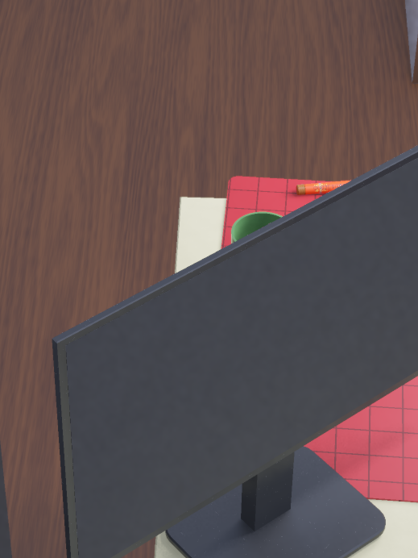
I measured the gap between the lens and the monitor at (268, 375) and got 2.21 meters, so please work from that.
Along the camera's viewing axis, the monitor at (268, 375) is 2.21 meters out.
